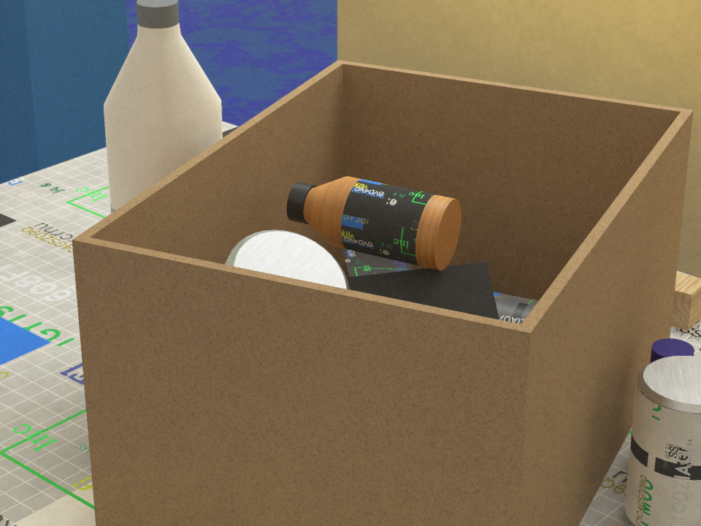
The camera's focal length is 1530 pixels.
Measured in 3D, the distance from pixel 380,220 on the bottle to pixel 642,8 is 0.677m.
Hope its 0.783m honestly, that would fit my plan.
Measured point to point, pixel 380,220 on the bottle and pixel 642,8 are 0.677m apart.
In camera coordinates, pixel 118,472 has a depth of 1.022m.
